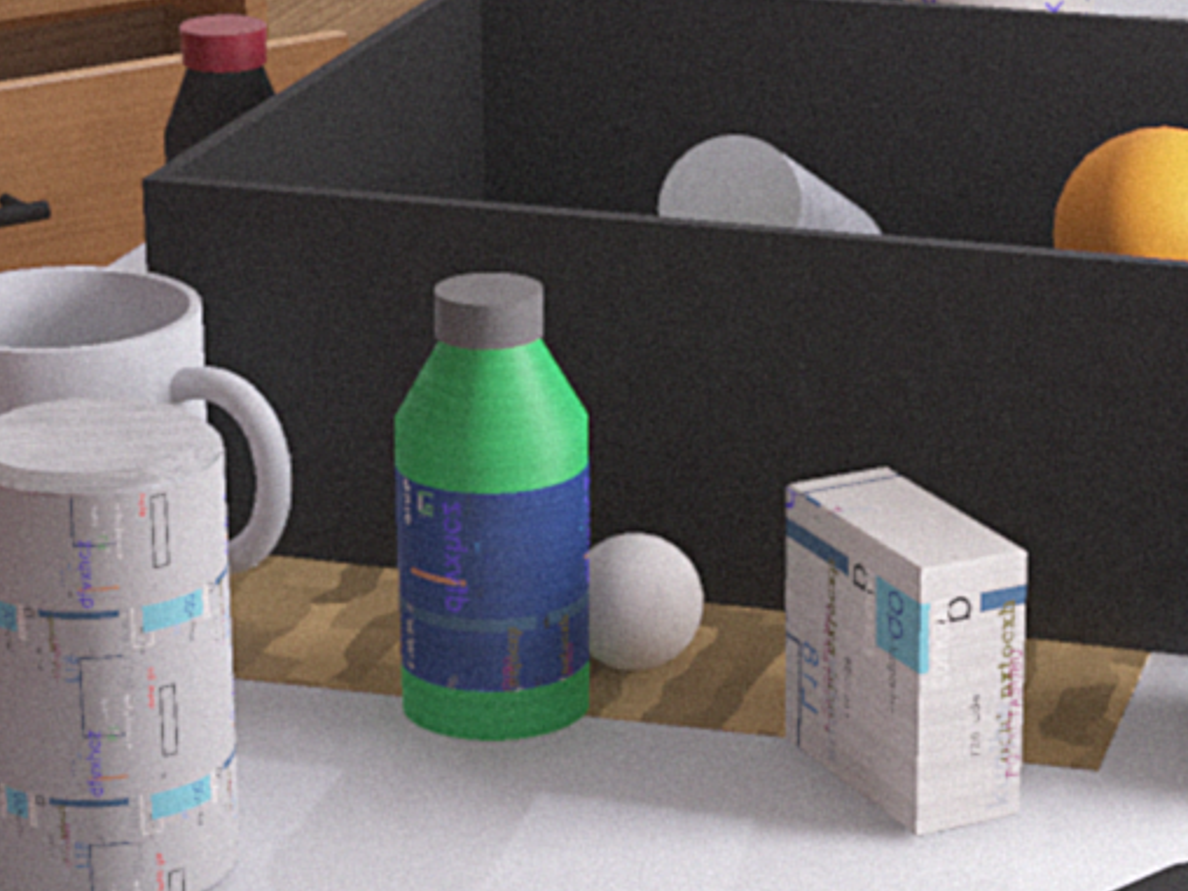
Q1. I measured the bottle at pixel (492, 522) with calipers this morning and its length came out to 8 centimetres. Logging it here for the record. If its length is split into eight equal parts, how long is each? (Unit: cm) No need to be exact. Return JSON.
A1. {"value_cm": 1}

